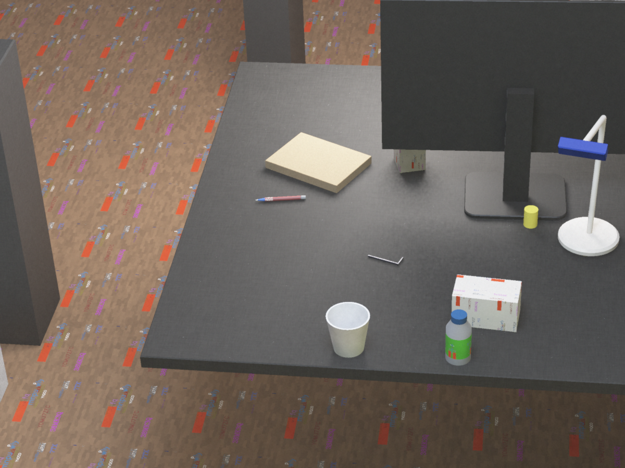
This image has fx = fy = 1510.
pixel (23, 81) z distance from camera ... 5.2 m
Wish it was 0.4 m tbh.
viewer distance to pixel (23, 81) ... 5.2 m
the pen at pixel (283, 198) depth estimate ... 3.3 m
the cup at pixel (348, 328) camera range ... 2.9 m
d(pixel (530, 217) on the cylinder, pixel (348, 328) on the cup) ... 0.5 m
